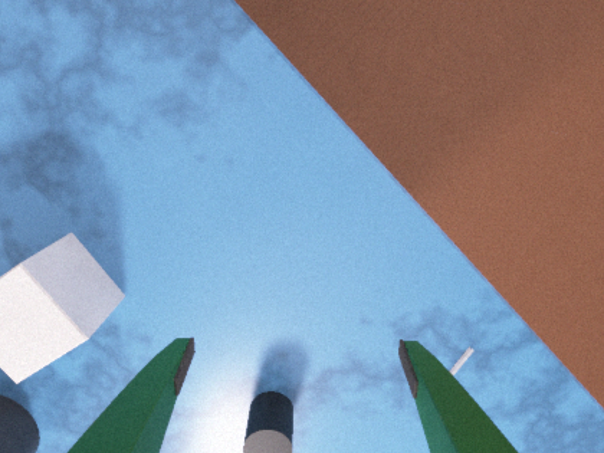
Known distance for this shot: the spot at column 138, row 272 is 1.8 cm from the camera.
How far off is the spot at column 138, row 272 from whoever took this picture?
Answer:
About 27.8 cm, going by the photo. Is 1.8 cm a typo?
